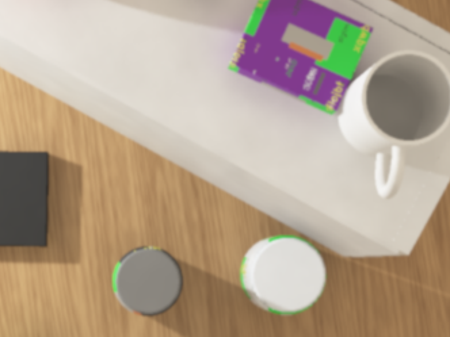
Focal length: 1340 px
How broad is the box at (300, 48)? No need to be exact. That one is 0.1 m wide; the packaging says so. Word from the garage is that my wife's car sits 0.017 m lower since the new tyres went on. 0.1 m
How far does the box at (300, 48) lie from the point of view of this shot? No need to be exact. ~1.16 m
